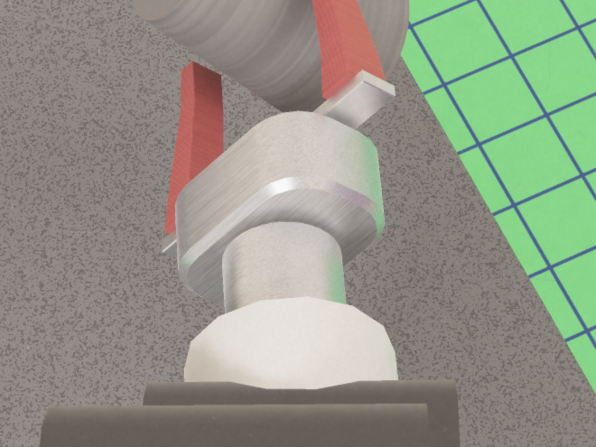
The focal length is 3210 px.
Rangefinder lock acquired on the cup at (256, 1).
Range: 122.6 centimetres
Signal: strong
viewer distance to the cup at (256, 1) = 122.6 centimetres.
